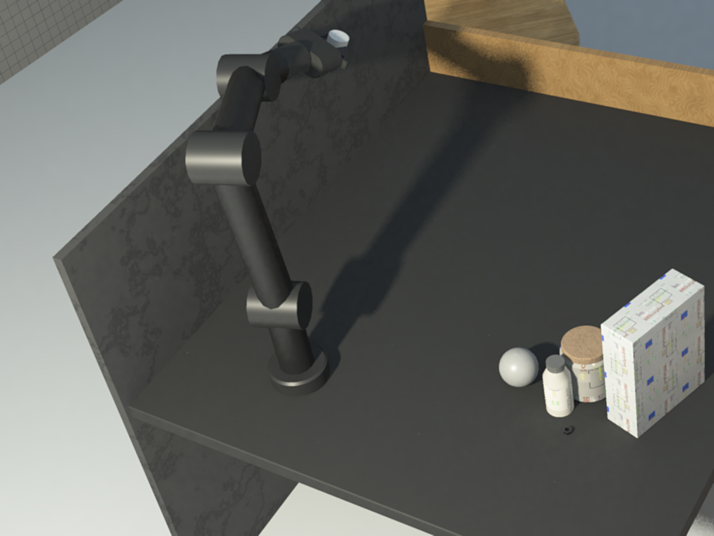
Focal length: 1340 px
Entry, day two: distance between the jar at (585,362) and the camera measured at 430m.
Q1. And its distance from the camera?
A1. I think there's been a mix-up: it looks like 2.17m, not 430m.

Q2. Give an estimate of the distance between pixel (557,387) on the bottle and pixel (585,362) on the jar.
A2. About 0.06m

